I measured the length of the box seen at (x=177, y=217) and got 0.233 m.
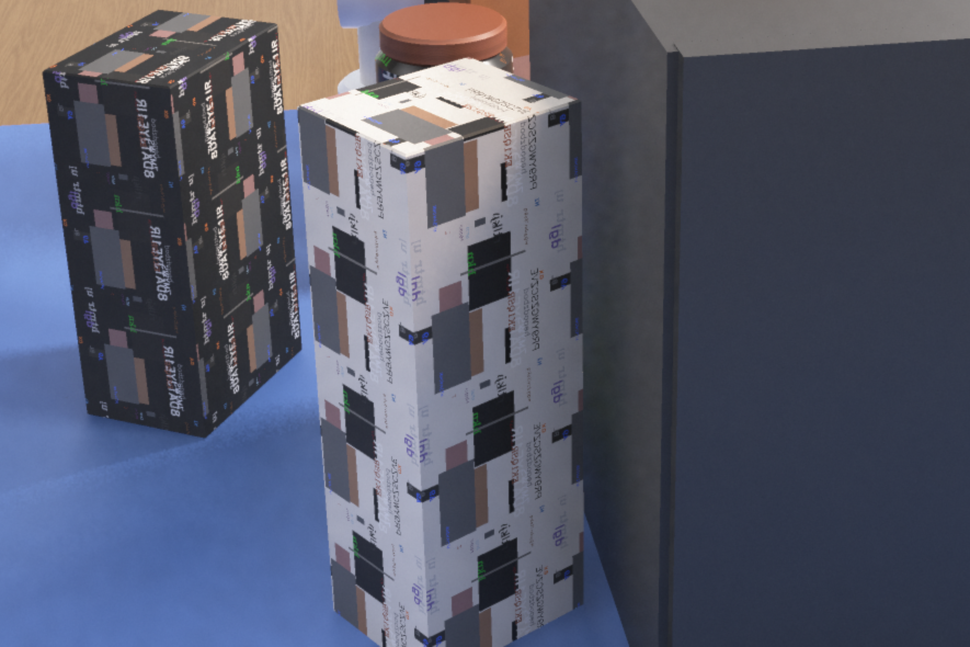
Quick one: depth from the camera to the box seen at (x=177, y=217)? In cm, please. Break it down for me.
Physical size ≈ 23.3 cm, as given
Edge pixels: (156, 10), (189, 434)
Size in pixels = sqrt((189 - 156)^2 + (434 - 10)^2) = 425 px
Focal length ≈ 1870 px
Depth = focal length * physical size / size in pixels = 1870 * 23.3 / 425 = 102.5 cm
